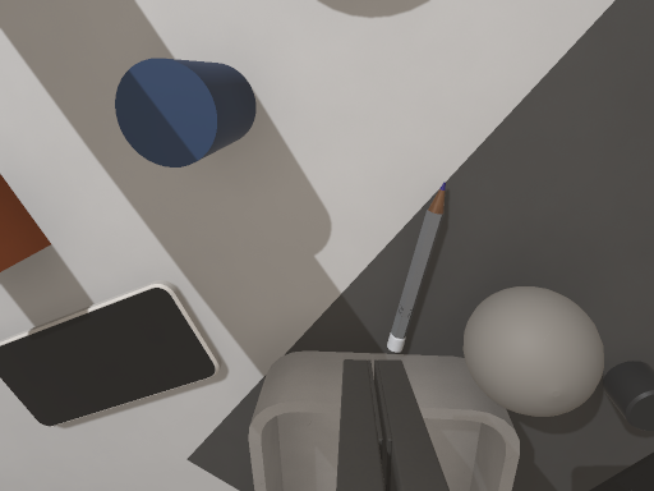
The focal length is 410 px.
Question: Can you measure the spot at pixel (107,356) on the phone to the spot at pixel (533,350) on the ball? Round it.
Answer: 26 cm

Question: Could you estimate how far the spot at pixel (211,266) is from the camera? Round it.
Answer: 25 cm

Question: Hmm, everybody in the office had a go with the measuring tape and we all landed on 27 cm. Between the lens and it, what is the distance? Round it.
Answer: 27 cm

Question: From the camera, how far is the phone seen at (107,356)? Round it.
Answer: 30 cm

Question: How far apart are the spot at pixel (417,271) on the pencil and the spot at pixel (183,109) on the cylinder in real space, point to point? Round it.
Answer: 16 cm

